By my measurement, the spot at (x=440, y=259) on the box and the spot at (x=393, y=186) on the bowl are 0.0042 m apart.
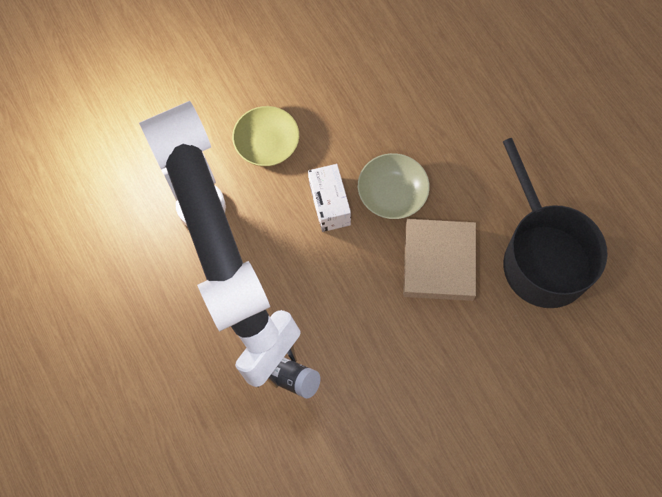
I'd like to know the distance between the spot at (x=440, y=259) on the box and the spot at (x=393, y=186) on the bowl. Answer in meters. 0.0042 m can't be right. It looks like about 0.22 m.
